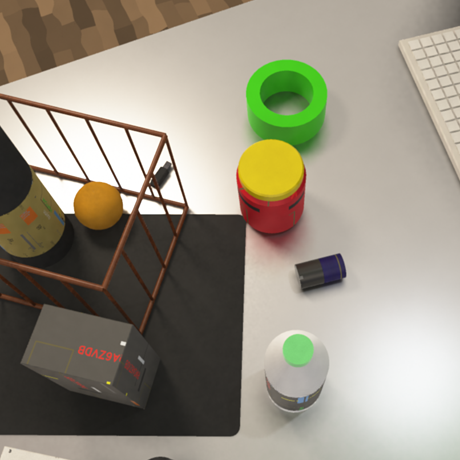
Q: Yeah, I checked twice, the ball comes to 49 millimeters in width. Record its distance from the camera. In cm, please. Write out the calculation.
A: True span = 4.9 cm (given)
Endpoints: (73, 205), (122, 205)
Apparent span = 122 - 73 = 49 px
Focal length: about 620 px
Depth = focal length * true span / apparent span = 620 * 4.9 / 49 = 62.0 cm
